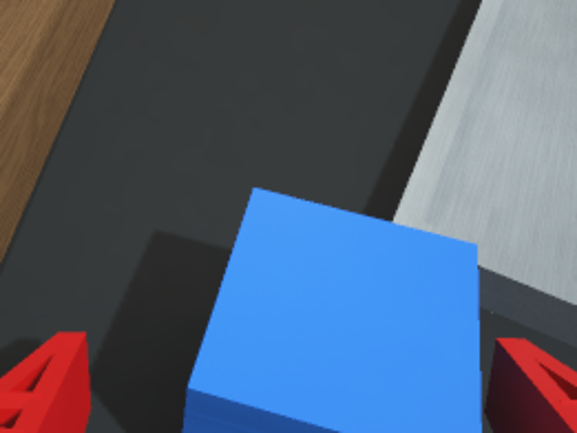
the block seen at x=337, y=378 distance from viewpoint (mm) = 100
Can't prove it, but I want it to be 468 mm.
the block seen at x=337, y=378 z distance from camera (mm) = 100
